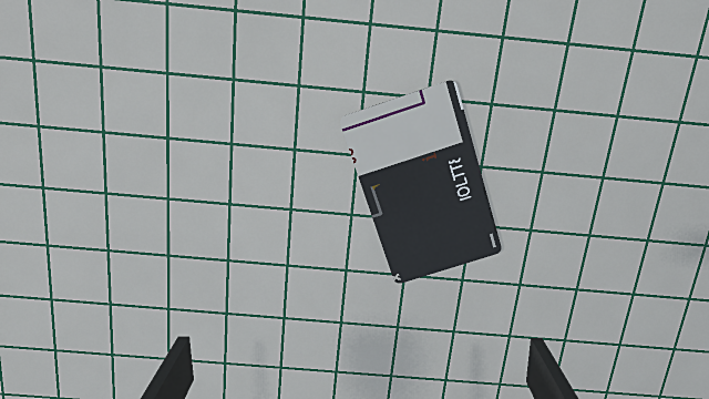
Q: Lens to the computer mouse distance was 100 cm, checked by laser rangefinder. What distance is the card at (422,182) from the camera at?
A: 24.7 cm.
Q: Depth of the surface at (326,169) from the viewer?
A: 24.5 cm.
